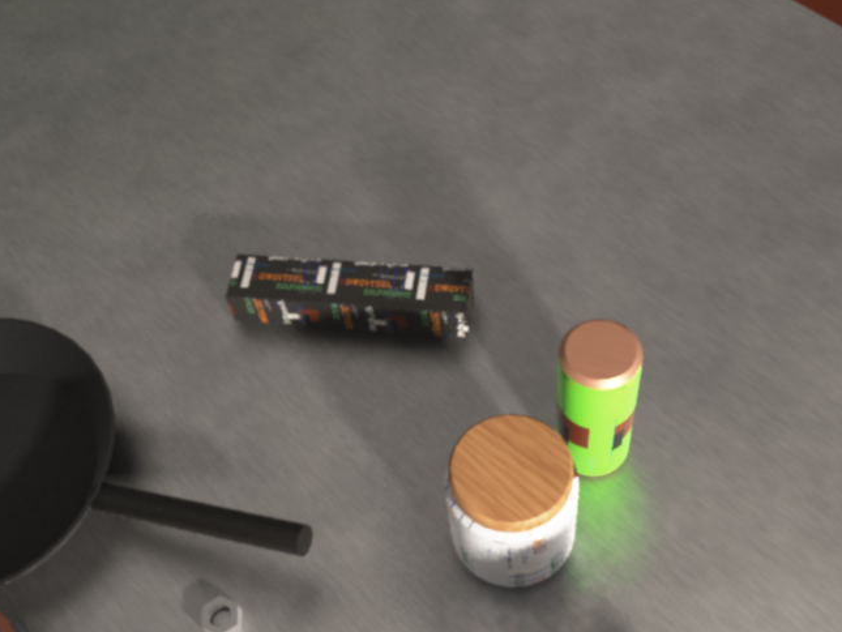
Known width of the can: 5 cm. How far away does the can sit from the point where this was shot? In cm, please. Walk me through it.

True size ~ 5.0 cm (your figure)
Edge pixels: (558, 394), (635, 400)
Size in pixels = sqrt((635 - 558)**2 + (400 - 394)**2) = 77 px
Focal length ~ 1150 px
Depth = focal length * true size / size in pixels = 1150 * 5.0 / 77 = 74.7 cm
